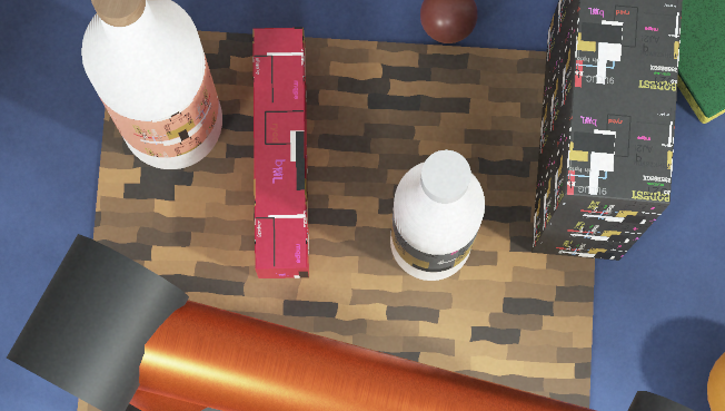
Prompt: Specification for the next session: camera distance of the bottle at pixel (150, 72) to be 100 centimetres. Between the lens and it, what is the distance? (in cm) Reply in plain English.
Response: 108.6 centimetres or so.

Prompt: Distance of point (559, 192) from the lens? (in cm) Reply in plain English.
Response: Maybe 110.6 centimetres.

